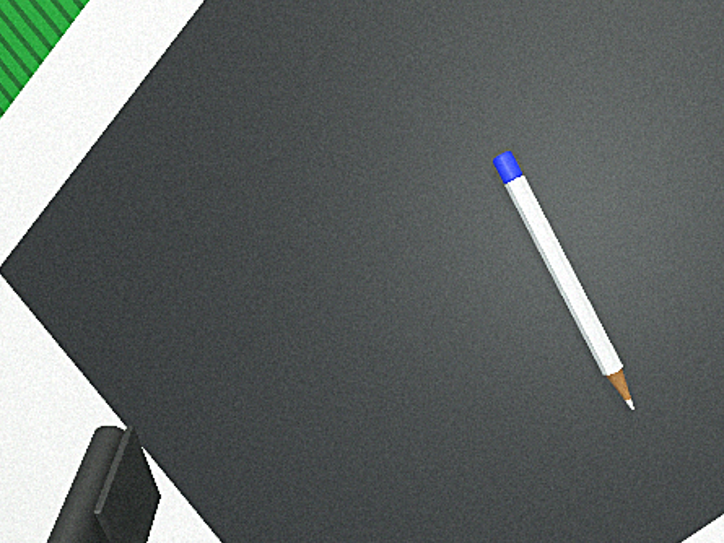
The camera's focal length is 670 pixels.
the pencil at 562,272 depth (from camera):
13.2 in.
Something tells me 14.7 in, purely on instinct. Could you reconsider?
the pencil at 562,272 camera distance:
13.2 in.
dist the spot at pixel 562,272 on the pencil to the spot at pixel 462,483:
5.3 in.
